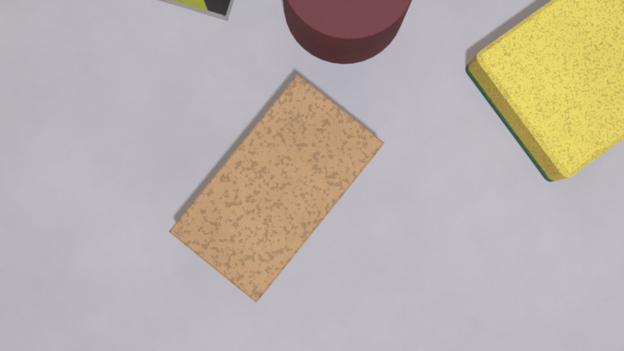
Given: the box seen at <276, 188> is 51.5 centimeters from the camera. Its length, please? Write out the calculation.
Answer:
Distance ≈ 51.5 cm, as given
Edge pixels: (212, 266), (341, 108)
Size in pixels = √((341 - 212)² + (266 - 108)²) = 204 px
Focal length ≈ 840 px
Actual size = distance · size in pixels / focal length = 51.5 · 204 / 840 = 12.5 cm
